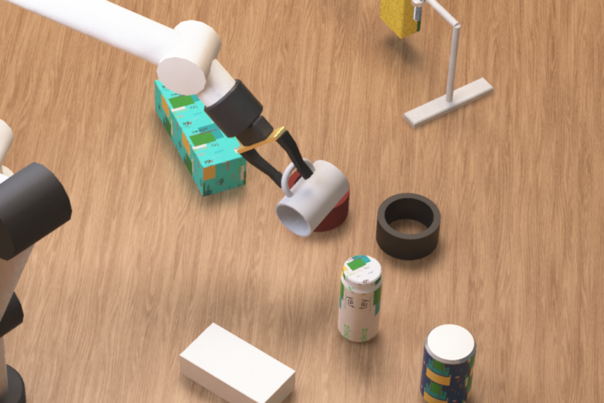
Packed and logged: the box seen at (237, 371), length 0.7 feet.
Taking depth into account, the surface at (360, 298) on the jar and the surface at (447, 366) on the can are 0.8 feet apart.
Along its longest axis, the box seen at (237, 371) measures 0.7 feet.
